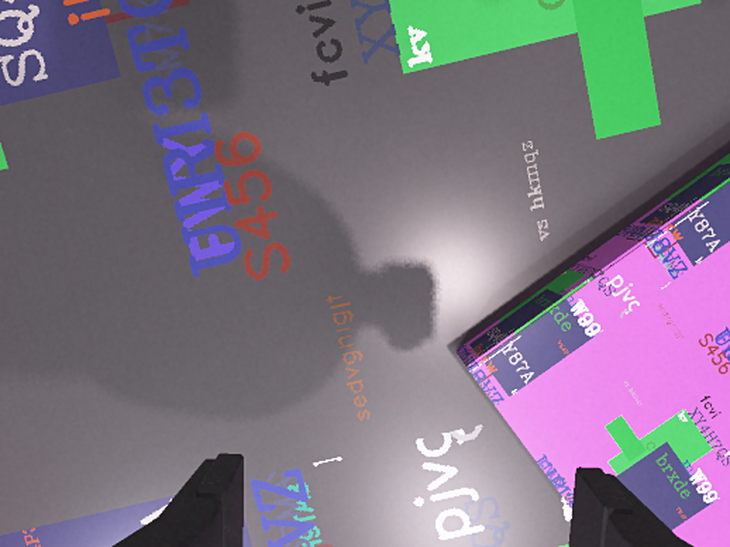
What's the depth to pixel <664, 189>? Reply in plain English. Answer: Seen from the camera, pixel <664, 189> lies at a depth of 0.225 m.
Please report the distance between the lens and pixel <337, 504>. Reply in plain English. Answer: Relative to the camera, pixel <337, 504> sits at a depth of 0.241 m.
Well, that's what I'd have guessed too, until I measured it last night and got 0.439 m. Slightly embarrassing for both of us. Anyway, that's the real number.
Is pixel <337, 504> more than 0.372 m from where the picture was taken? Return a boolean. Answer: true
